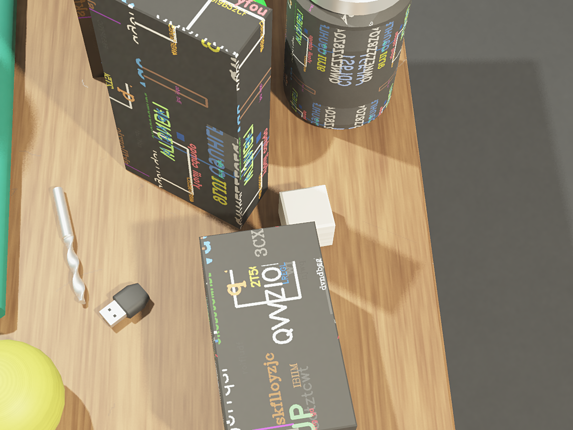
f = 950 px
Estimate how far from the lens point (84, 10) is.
61.1 centimetres.
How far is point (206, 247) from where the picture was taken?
52.8 centimetres.
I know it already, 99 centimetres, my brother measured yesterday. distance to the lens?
99 centimetres.
